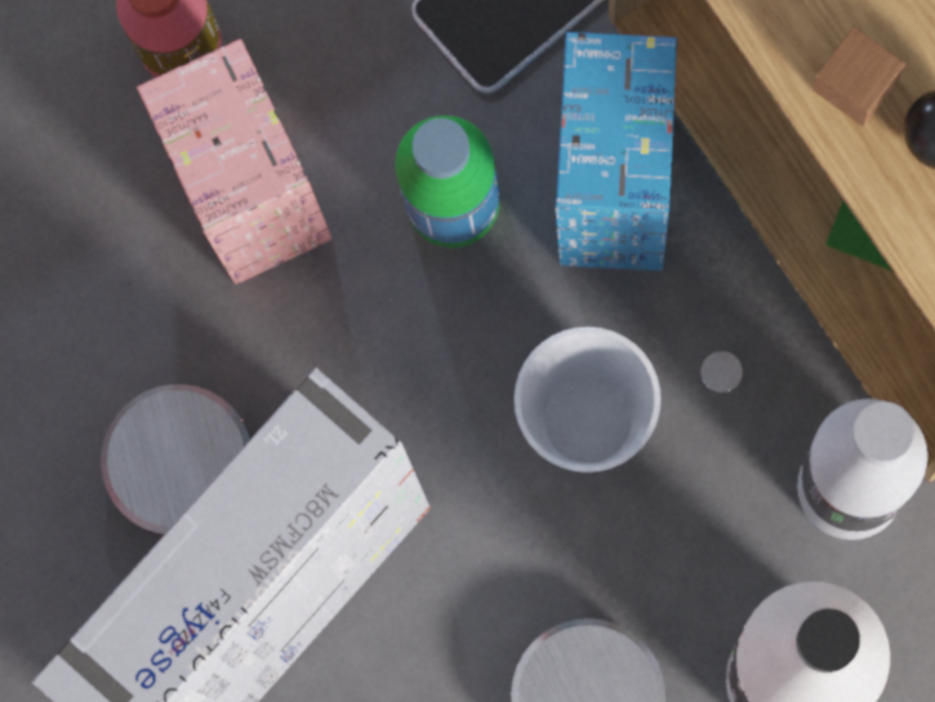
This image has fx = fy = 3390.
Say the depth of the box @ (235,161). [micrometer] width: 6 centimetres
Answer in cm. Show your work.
True size = 6.0 cm (given)
Endpoints: (183, 187), (287, 138)
Size in the image = sqrt((287 - 183)**2 + (187 - 138)**2) = 115 px
Distance from the camera = focal length * true size / size in the image = 3390 * 6.0 / 115 = 176.9 cm
